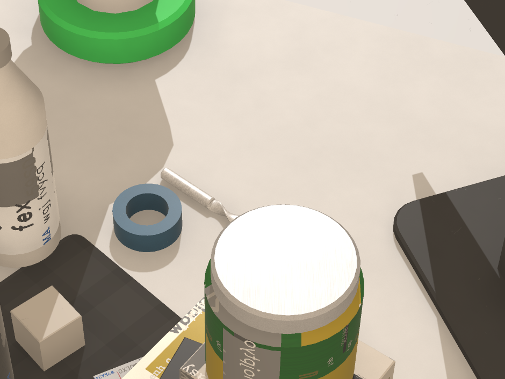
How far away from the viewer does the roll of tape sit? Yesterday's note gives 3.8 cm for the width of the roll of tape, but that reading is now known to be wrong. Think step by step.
Actual size ~ 5.1 cm
Edge pixels: (113, 217), (181, 217)
Apparent size = 181 - 113 = 68 px
Focal length ~ 1380 px
Distance from the camera = focal length * actual size / apparent size = 1380 * 5.1 / 68 = 103.5 cm
